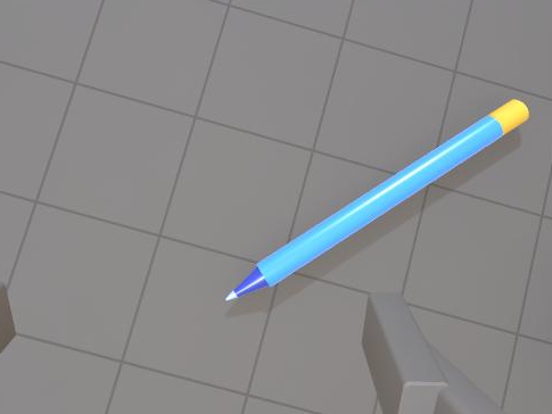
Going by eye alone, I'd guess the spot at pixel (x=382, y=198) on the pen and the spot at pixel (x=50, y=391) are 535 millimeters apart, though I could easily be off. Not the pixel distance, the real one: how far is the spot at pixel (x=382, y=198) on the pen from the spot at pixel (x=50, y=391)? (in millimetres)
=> 146
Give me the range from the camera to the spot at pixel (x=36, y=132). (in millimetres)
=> 164
